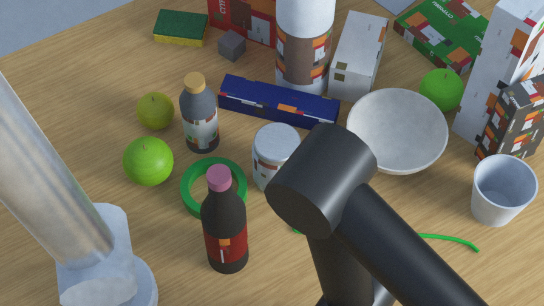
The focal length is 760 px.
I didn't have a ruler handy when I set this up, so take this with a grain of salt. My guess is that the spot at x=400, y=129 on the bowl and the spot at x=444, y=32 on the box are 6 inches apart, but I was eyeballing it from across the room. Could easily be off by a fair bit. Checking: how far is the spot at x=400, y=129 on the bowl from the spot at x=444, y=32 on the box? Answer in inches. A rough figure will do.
approx. 8 inches
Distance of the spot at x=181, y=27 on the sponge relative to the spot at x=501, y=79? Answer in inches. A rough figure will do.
approx. 22 inches
